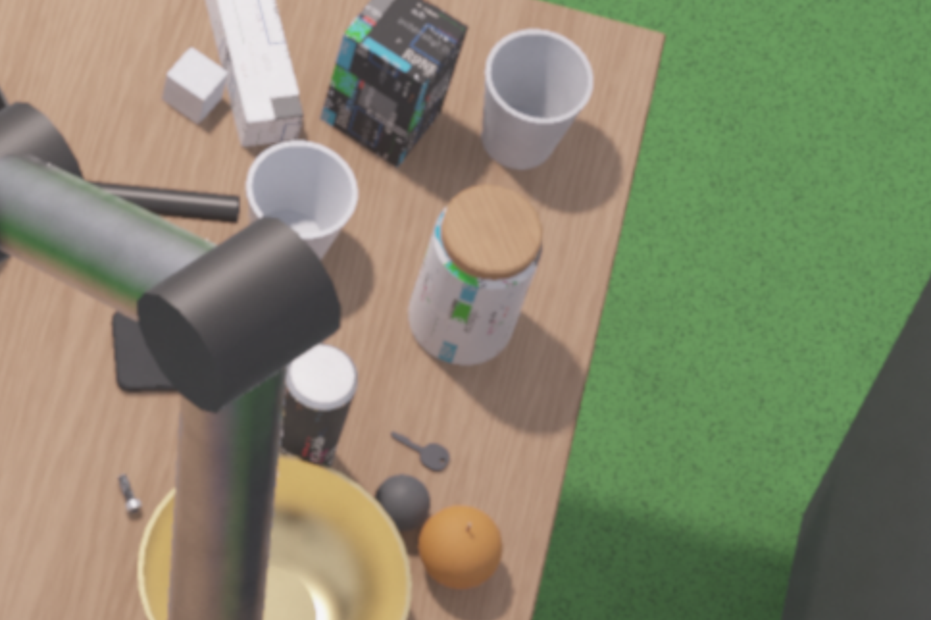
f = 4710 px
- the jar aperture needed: 8 cm
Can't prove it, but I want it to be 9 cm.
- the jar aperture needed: 8 cm
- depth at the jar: 342 cm
